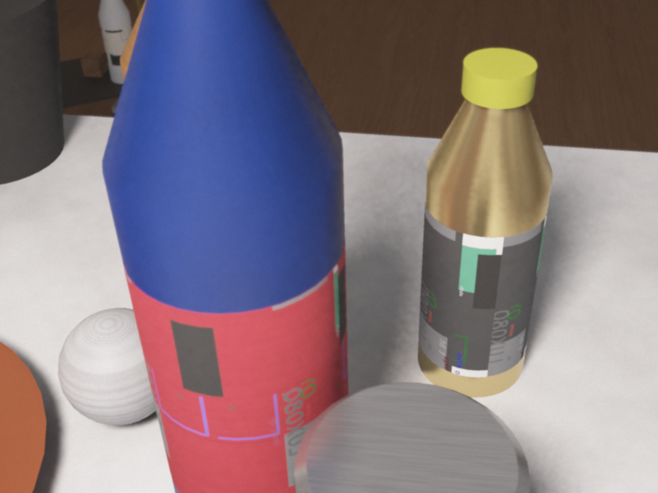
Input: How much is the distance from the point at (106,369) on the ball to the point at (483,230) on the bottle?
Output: 18.1 cm
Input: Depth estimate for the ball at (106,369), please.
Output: 38.7 cm
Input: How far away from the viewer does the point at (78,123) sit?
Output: 67 cm
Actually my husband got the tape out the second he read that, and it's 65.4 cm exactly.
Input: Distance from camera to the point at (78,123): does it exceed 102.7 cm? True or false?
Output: false
